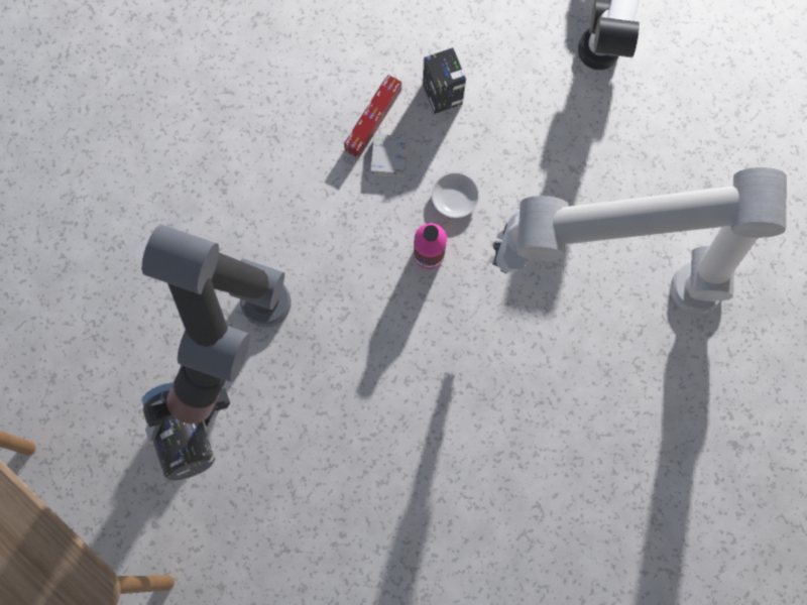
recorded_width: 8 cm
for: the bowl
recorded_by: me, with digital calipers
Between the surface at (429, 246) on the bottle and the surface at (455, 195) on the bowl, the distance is 16 cm.
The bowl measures 8 cm across.
